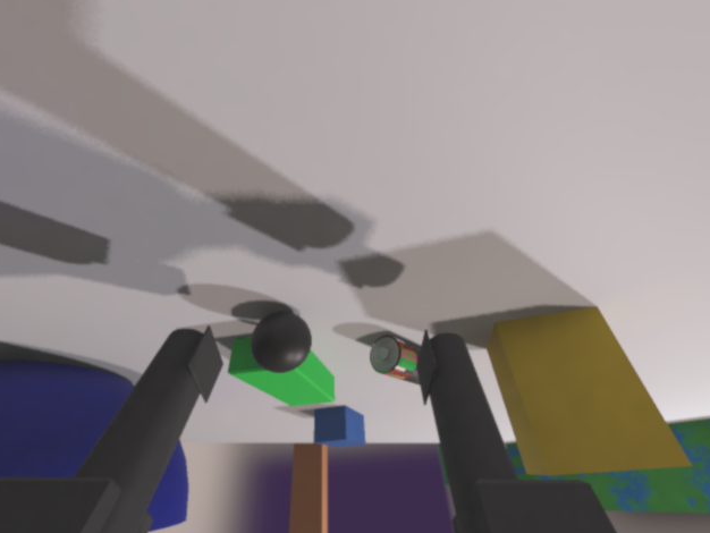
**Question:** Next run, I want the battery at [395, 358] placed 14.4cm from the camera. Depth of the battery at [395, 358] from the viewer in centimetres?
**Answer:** 15.7cm

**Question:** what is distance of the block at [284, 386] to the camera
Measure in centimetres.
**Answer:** 17.3cm

